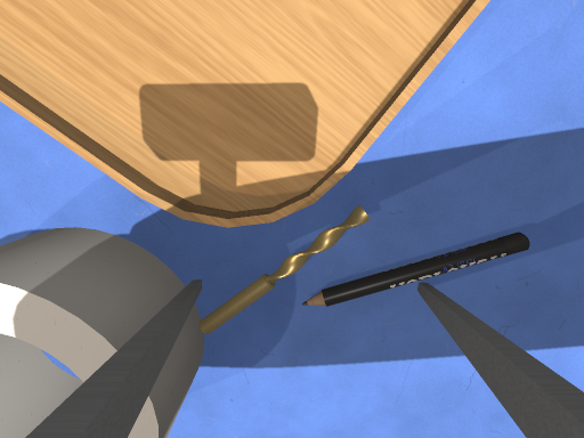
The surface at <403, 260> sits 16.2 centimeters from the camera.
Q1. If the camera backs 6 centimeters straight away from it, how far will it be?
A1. It works out to 22.2 centimeters.

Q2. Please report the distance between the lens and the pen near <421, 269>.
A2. The depth is 15.3 centimeters.

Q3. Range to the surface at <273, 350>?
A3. 18.4 centimeters.

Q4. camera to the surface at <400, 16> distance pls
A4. Depth: 12.5 centimeters.

